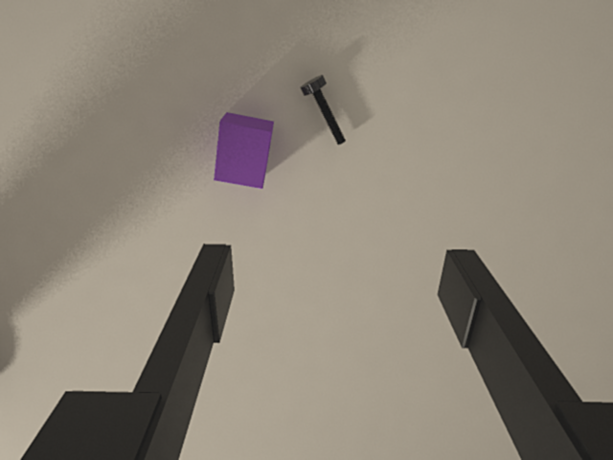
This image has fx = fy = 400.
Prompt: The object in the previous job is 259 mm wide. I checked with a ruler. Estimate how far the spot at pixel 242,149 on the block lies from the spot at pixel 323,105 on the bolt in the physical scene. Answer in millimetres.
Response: 44

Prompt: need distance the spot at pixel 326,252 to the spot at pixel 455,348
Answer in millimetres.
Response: 118

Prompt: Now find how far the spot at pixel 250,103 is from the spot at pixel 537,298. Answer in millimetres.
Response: 212

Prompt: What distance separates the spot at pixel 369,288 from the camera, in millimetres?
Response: 249

